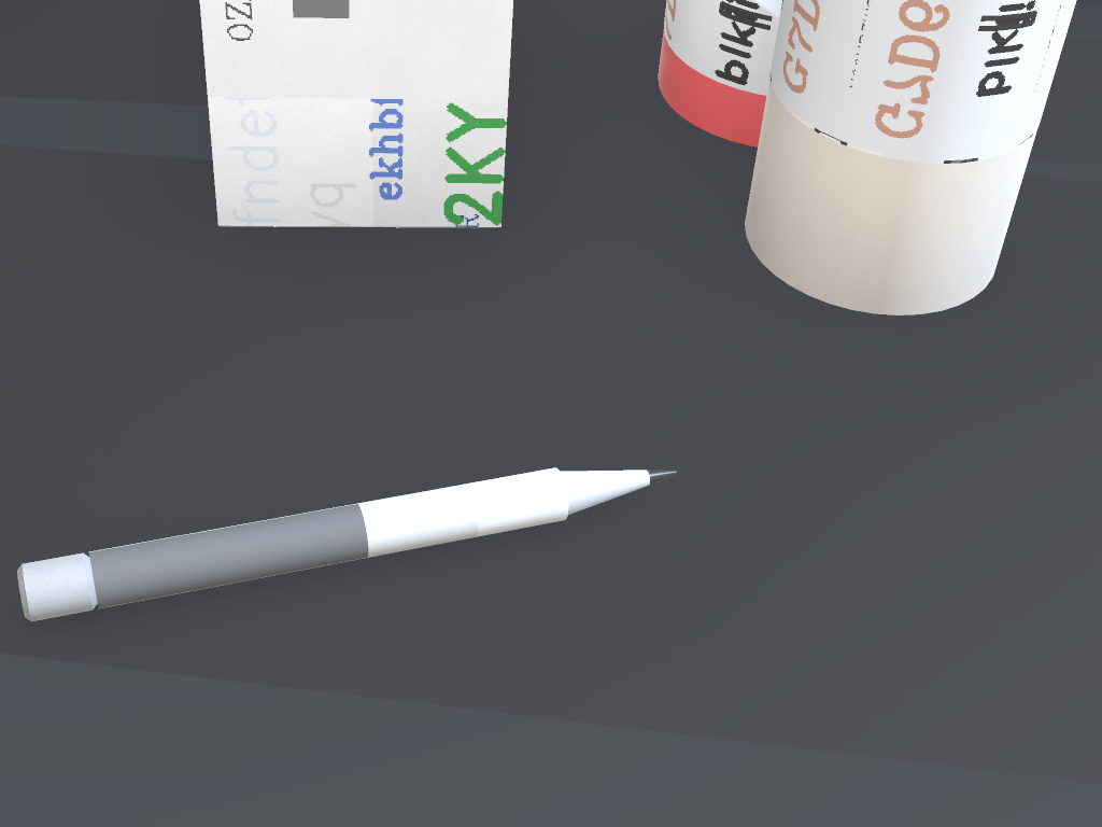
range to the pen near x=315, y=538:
11 inches.
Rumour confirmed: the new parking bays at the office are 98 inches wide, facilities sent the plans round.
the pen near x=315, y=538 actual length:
5 inches.
